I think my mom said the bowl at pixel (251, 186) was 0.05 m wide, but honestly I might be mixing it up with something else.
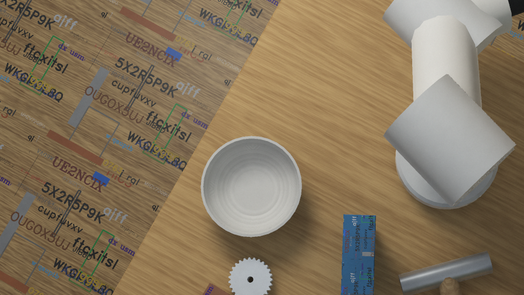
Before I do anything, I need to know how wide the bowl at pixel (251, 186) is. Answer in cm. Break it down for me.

Distance from the camera ~ 163.6 cm
Edge pixels: (215, 222), (286, 150)
Size in the image = sqrt((286 - 215)**2 + (222 - 150)**2) = 101 px
Focal length ~ 1370 px
True size = distance from the camera * size in the image / focal length = 163.6 * 101 / 1370 = 12.1 cm
